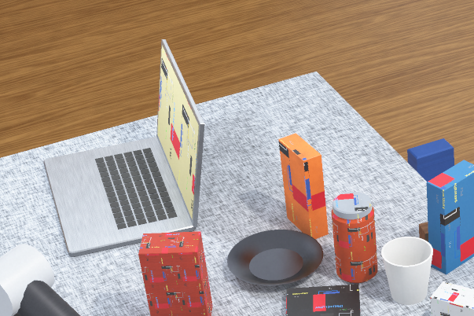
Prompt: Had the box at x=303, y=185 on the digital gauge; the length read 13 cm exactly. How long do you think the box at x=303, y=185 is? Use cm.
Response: 13 cm.

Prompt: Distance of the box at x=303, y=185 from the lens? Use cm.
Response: About 177 cm.

